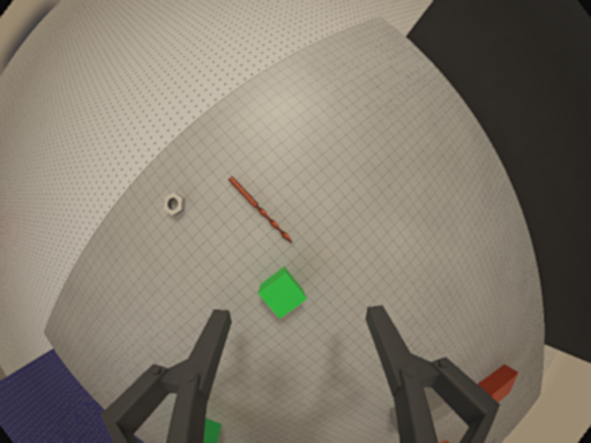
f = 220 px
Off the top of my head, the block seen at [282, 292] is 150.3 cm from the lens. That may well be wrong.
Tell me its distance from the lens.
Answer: 15 cm.
